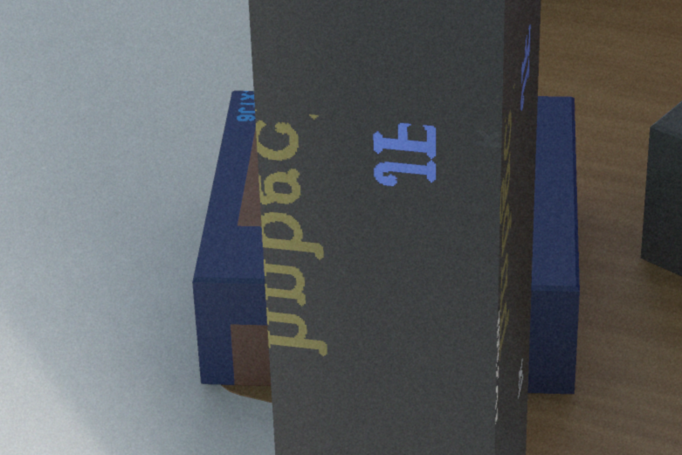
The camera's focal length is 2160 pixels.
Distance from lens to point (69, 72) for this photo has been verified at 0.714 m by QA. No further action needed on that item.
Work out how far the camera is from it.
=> 0.714 m.
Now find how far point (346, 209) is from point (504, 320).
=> 0.044 m.
